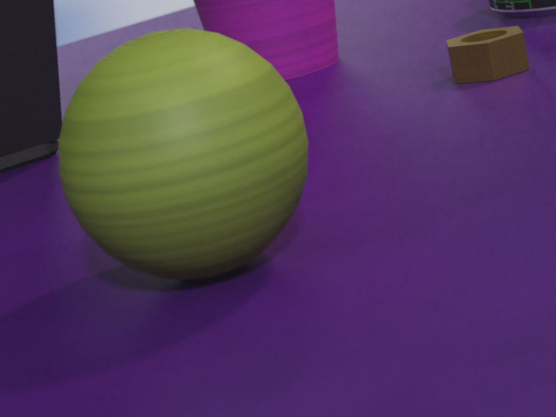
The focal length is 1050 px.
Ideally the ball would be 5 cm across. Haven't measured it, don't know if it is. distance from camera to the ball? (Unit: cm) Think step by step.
Real size ~ 5.4 cm
Edges: (59, 153), (307, 153)
Size in pixels = 307 - 59 = 248 px
Distance from the camera = focal length * real size / size in pixels = 1050 * 5.4 / 248 = 22.9 cm
